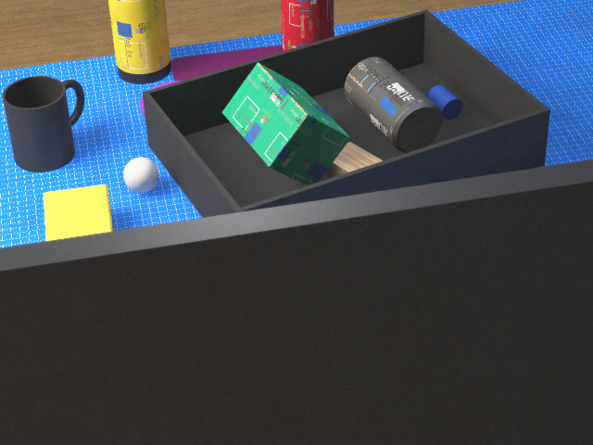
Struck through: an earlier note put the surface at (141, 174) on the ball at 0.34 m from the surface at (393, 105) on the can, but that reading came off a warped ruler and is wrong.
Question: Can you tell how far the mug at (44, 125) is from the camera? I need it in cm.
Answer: 152.2

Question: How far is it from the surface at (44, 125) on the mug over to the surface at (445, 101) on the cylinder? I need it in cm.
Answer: 46.9

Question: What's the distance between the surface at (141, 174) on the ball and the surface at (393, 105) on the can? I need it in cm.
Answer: 29.6

